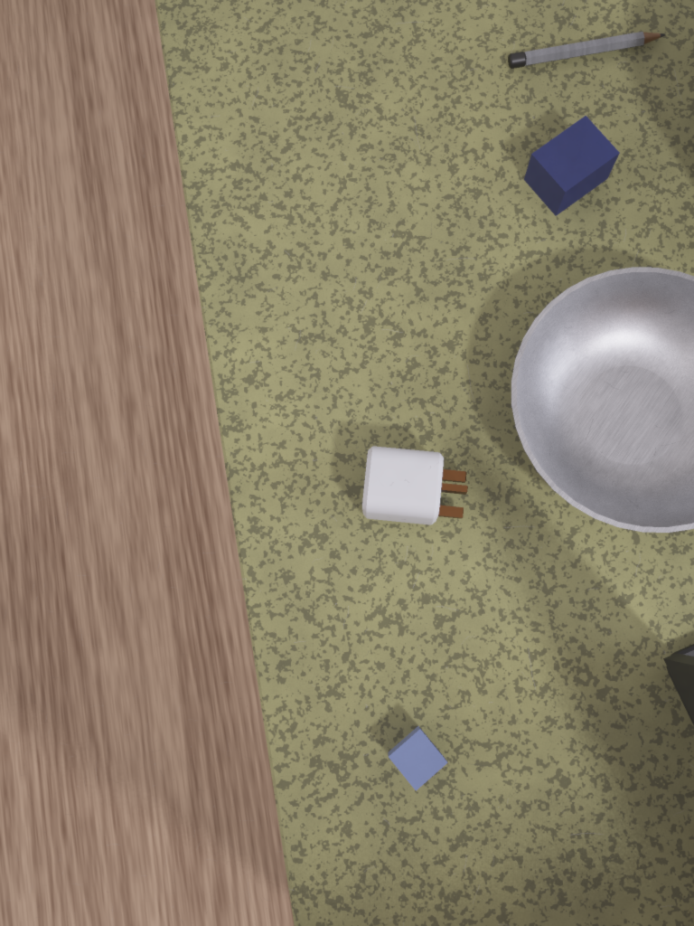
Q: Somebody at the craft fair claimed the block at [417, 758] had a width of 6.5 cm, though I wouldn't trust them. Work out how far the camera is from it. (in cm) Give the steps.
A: Physical size ≈ 2.3 cm
Endpoints: (400, 772), (433, 745)
Size in pixels = √((433 - 400)² + (772 - 745)²) = 43 px
Focal length ≈ 910 px
Depth = focal length × physical size / size in pixels = 910 × 2.3 / 43 = 48.7 cm
